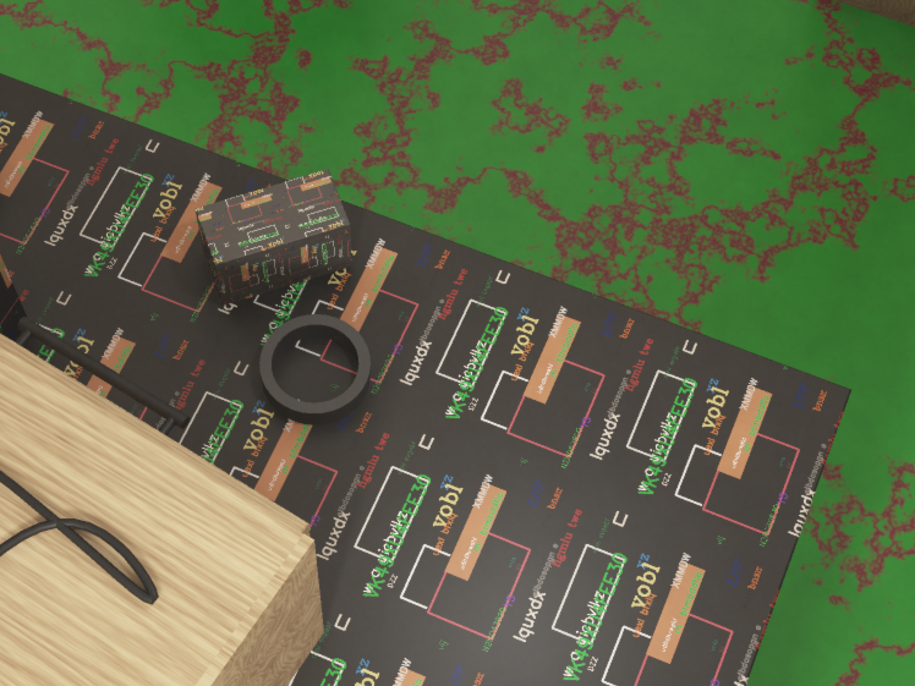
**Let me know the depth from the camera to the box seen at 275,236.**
Approx. 1.36 m

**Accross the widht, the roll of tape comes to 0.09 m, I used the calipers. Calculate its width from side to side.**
0.09 m

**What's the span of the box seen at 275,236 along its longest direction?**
Approx. 0.12 m

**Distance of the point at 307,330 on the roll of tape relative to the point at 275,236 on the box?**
Approx. 0.08 m

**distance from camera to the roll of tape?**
Approx. 1.32 m

